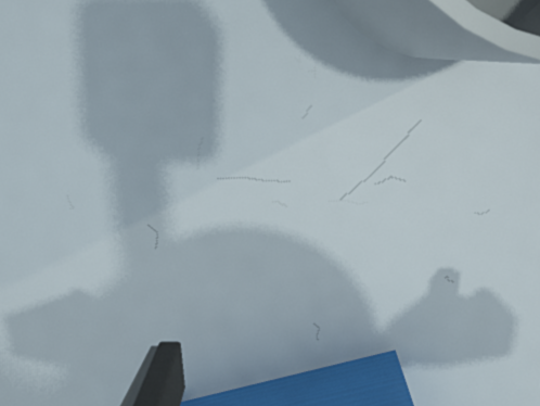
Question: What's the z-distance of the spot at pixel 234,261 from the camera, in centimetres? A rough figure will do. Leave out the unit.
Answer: 18

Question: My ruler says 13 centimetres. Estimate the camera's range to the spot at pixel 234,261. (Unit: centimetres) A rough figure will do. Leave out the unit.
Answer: 13

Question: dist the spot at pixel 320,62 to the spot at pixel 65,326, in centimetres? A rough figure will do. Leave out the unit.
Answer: 10

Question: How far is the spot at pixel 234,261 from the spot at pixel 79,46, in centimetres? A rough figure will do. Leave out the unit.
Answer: 7

